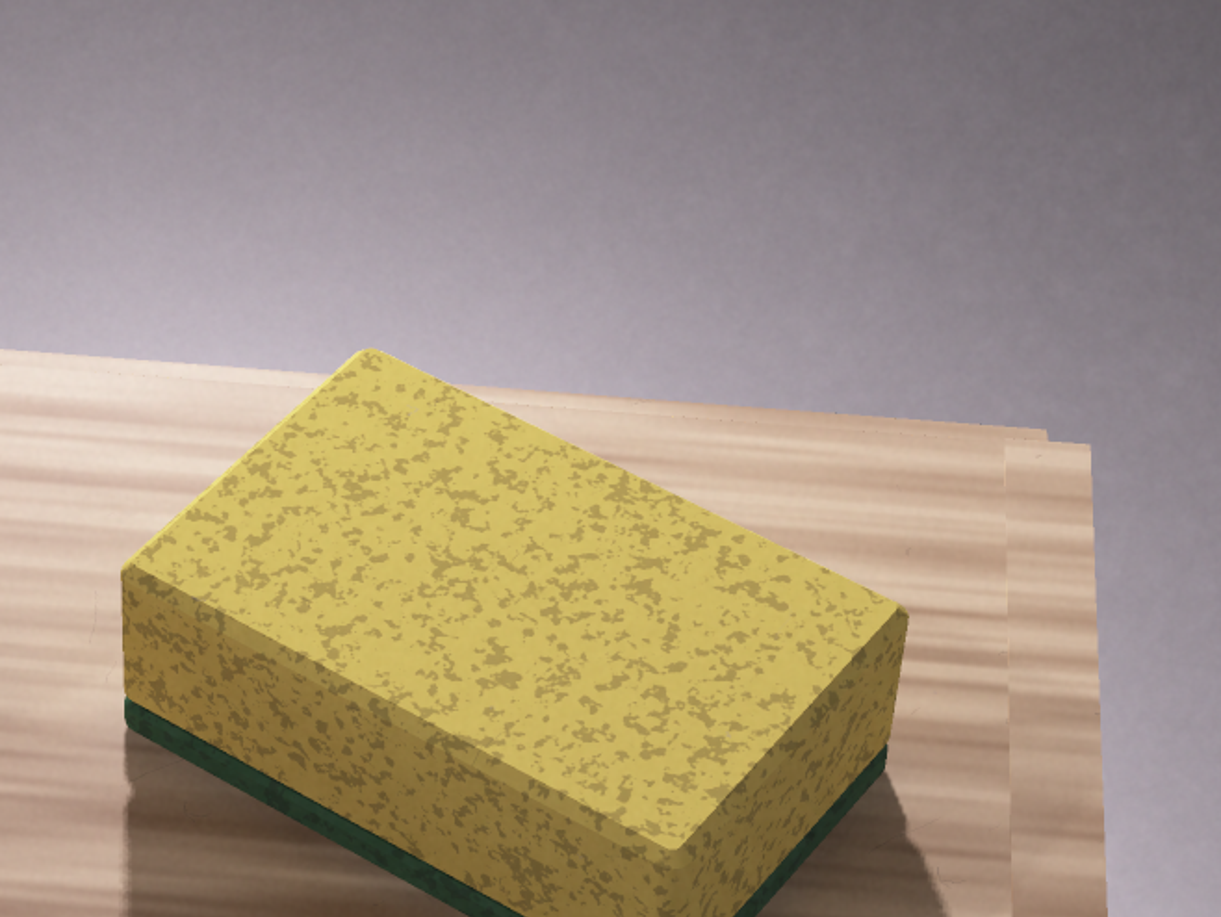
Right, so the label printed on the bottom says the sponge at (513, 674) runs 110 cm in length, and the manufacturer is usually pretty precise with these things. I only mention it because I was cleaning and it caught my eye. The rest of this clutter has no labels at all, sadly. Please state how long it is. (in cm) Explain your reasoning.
110 cm can't be right, so I'll go by the picture.
Distance from the camera ≈ 66.8 cm
Endpoints: (202, 494), (824, 838)
Apparent size = √((824 - 202)² + (838 - 494)²) = 711 px
Focal length ≈ 4240 px
Actual size = distance from the camera · apparent size / focal length = 66.8 · 711 / 4240 = 11.2 cm
